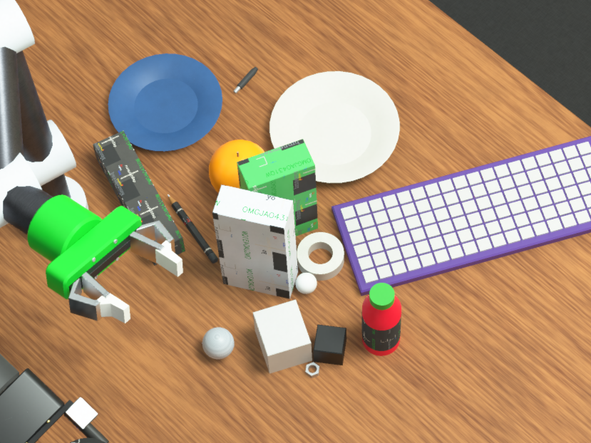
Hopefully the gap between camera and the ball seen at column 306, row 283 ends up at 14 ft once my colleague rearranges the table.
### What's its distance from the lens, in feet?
Approximately 7.6 ft

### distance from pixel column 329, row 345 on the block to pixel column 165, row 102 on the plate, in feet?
Approximately 1.4 ft

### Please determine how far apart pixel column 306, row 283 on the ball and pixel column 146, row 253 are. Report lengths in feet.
Approximately 1.2 ft

